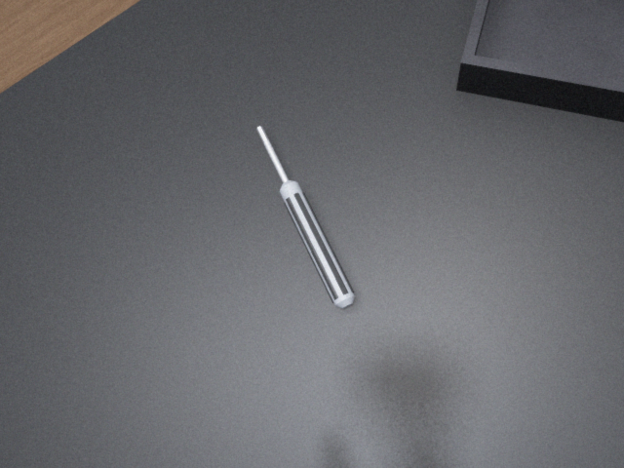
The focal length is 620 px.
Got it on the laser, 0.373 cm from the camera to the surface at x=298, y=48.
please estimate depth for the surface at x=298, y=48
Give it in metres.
0.373 cm can't be right. It looks like about 0.373 metres.
